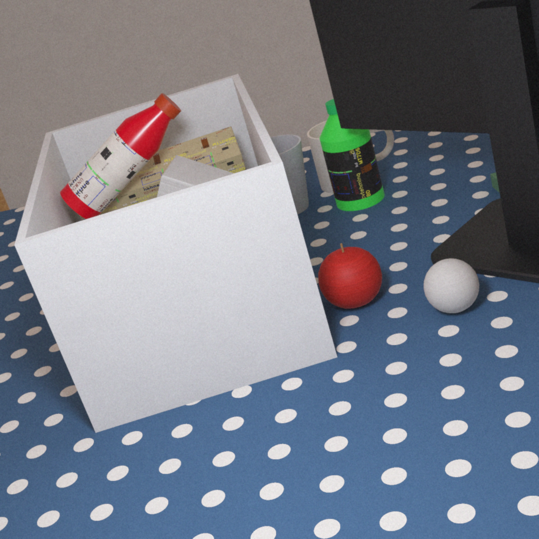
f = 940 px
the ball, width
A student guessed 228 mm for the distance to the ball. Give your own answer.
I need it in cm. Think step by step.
Depth ≈ 96.1 cm
Opposite edges: (432, 266), (471, 305)
Span in pixels = √((471 − 432)² + (305 − 266)²) = 55 px
True span = depth × span in pixels / focal length = 96.1 × 55 / 940 = 5.6 cm
